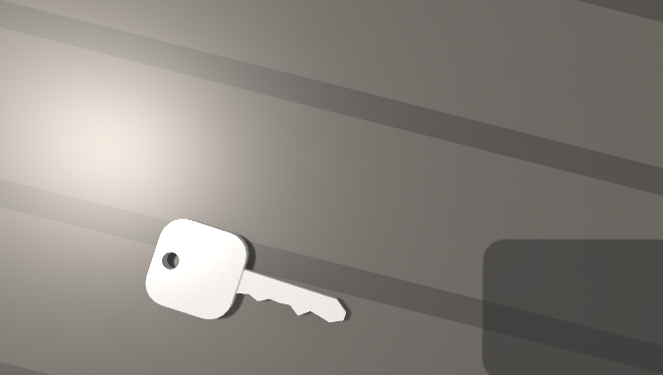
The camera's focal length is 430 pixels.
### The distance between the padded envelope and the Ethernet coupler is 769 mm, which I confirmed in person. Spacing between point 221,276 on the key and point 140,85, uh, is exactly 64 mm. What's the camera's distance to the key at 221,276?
125 mm

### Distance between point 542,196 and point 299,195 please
75 mm

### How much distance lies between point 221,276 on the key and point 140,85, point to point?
64 mm

